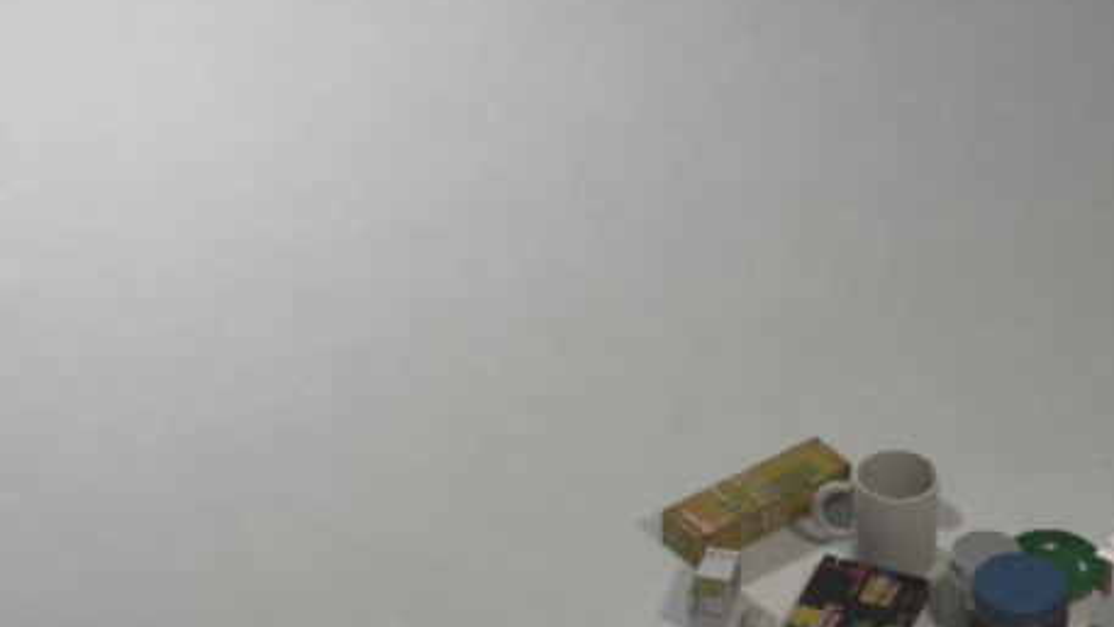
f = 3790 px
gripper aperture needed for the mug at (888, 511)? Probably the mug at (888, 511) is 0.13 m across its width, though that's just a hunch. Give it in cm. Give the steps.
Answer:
Distance from the camera ≈ 337.0 cm
Edge pixels: (812, 512), (937, 512)
Apparent span = 937 − 812 = 125 px
True span = distance from the camera × apparent span ÷ focal length = 337.0 × 125 ÷ 3790 = 11.1 cm
